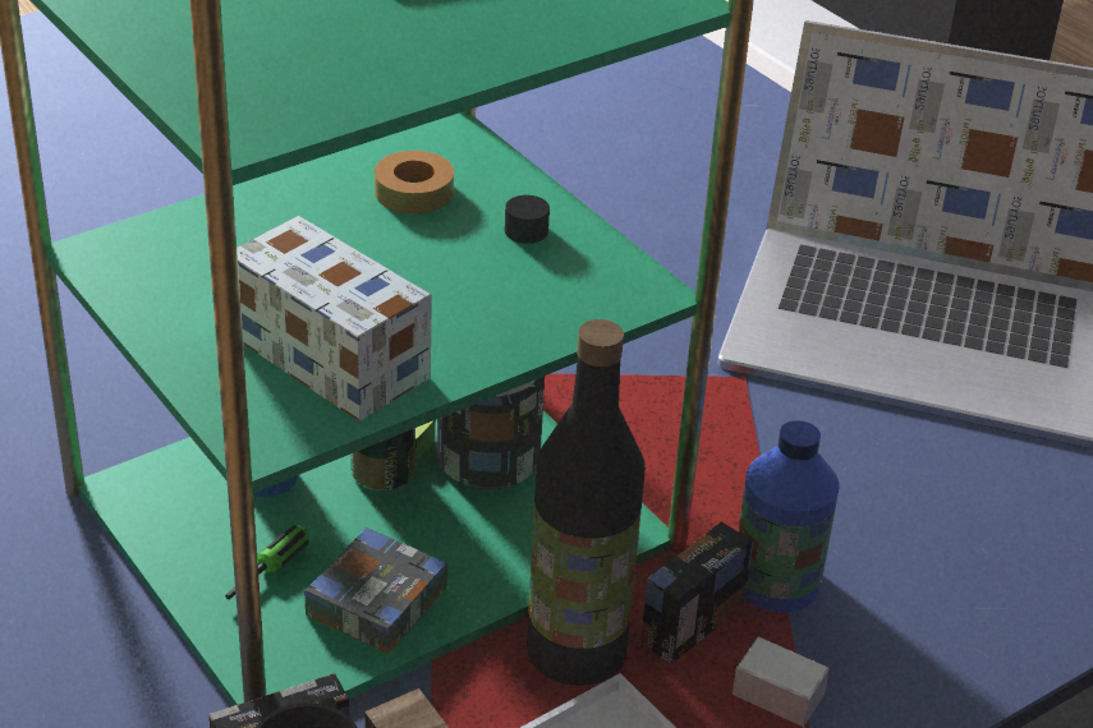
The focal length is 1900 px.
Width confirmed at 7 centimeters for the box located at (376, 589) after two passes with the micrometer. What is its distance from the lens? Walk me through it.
True size = 7.0 cm (from the question)
Endpoints: (329, 567), (424, 611)
Size in the image = √((424 - 329)² + (611 - 567)²) = 105 px
Distance from the camera = focal length · true size / size in the image = 1900 · 7.0 / 105 = 126.7 cm
